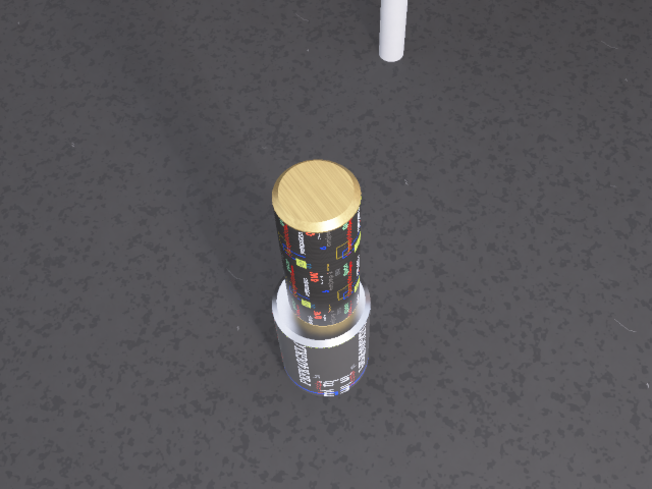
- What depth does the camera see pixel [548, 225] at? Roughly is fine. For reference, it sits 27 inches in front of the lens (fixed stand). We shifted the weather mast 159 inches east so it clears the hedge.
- 27 inches
